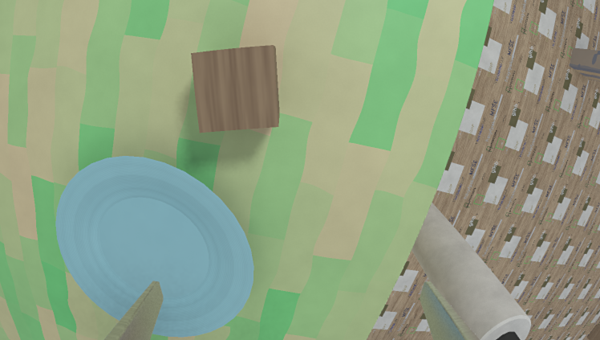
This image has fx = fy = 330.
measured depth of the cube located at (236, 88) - 18.9cm
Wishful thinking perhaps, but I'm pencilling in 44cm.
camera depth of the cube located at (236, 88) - 18.9cm
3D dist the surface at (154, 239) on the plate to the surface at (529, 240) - 177.2cm
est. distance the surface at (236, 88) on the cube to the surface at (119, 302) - 25.1cm
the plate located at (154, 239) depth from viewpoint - 27.1cm
